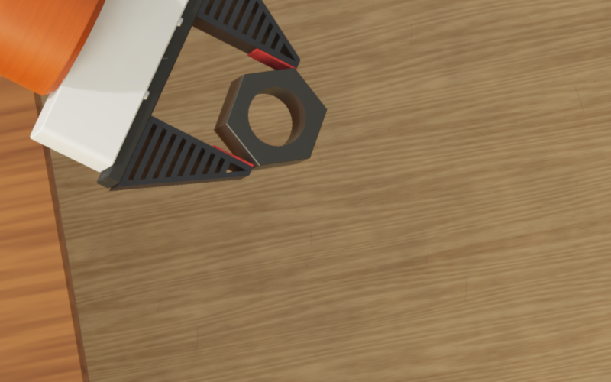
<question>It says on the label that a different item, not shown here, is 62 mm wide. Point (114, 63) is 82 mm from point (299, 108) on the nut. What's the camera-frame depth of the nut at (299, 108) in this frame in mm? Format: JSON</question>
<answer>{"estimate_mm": 992}</answer>
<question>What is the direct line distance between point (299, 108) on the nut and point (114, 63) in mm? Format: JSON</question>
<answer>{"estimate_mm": 82}</answer>
